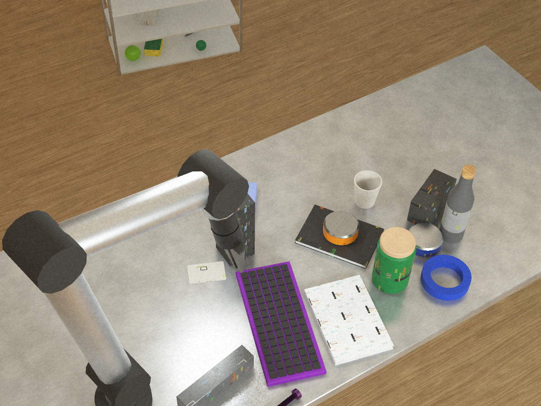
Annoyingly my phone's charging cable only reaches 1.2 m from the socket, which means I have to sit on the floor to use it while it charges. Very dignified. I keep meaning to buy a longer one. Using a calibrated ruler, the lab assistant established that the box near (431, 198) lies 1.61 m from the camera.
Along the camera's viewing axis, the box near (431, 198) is 1.61 m out.
